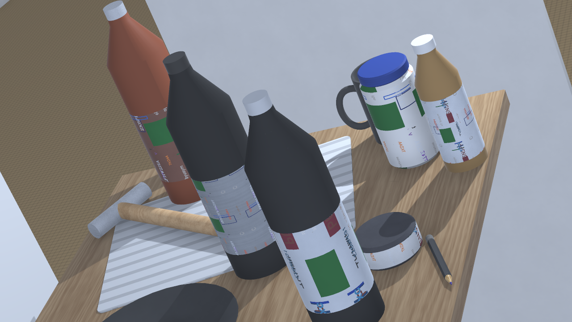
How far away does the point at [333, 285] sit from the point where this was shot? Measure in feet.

5.9

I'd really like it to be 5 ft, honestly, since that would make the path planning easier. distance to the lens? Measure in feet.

5.9

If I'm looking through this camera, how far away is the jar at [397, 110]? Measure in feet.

6.8

